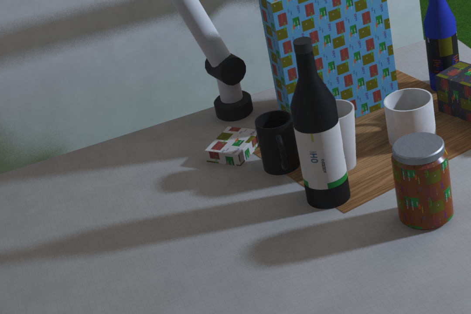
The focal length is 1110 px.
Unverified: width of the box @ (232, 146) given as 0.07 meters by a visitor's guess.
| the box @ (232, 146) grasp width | 0.09 meters |
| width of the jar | 0.09 meters |
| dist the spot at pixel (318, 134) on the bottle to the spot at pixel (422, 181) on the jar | 0.19 meters |
